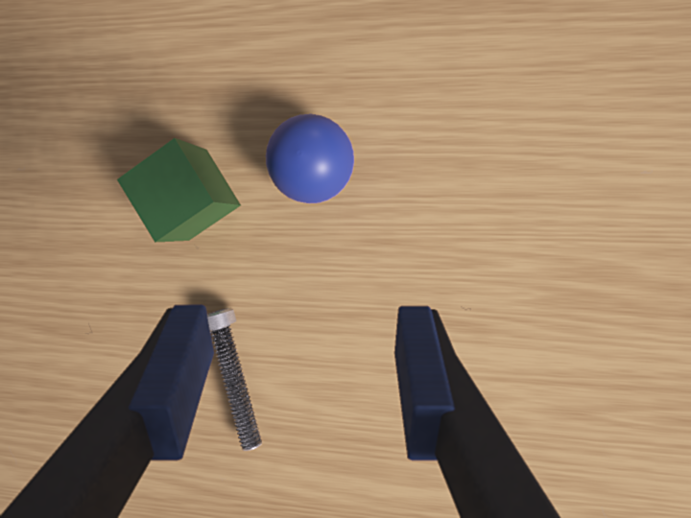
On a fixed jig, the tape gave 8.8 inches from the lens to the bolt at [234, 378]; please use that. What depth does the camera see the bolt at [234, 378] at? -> 8.8 inches
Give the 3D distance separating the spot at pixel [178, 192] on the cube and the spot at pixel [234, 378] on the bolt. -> 3.3 inches
